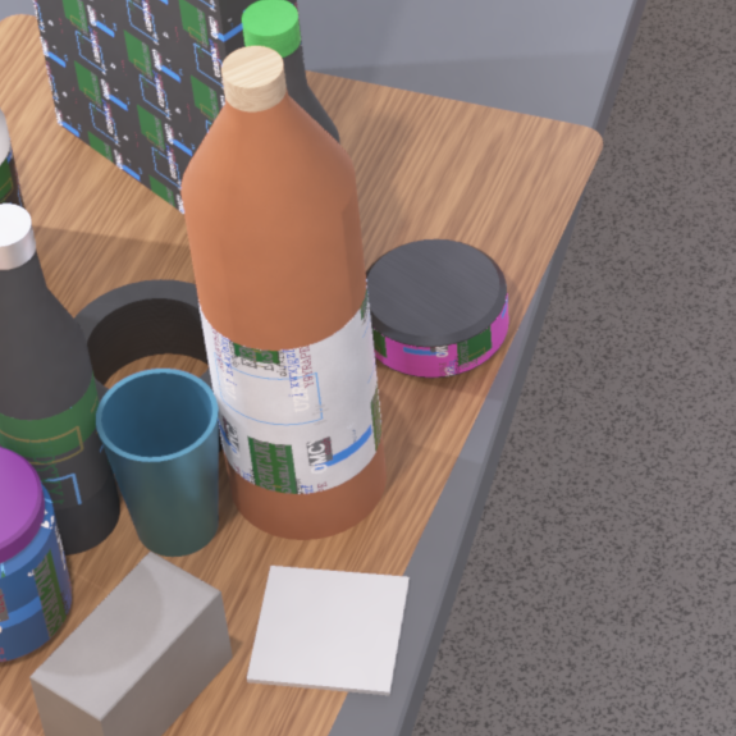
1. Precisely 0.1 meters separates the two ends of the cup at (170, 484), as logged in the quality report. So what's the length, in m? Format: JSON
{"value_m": 0.1}
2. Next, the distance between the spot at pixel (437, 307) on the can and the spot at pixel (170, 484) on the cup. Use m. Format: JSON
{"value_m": 0.2}
